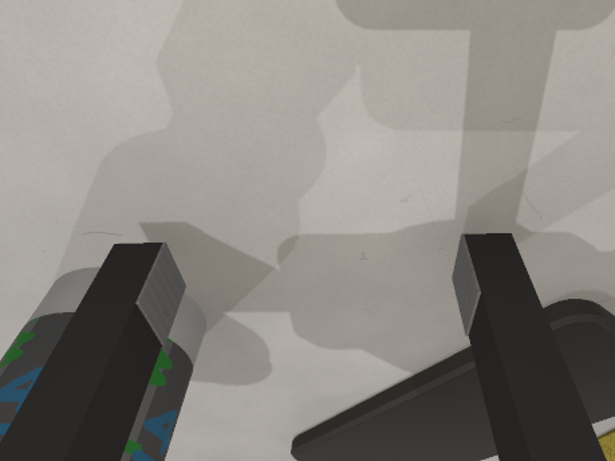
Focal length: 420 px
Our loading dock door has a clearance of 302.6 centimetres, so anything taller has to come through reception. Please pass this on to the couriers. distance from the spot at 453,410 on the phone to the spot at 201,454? 14.1 centimetres
